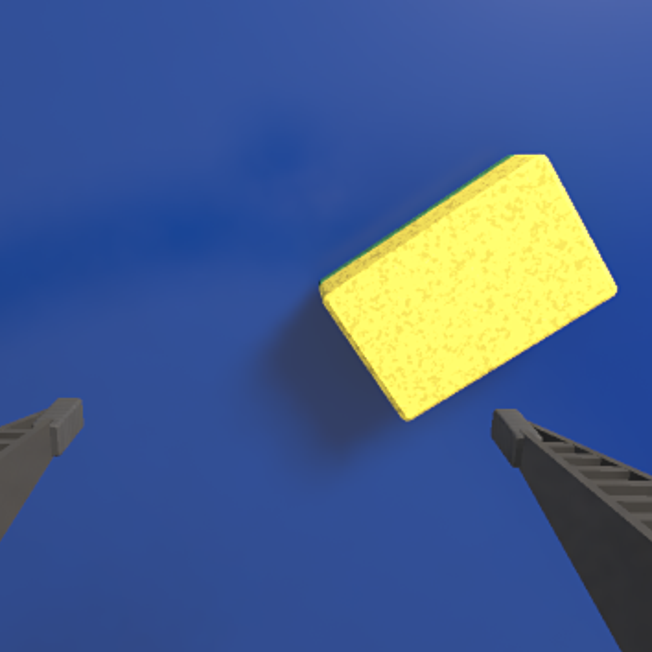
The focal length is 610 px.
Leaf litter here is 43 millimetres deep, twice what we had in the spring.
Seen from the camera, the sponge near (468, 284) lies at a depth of 219 millimetres.
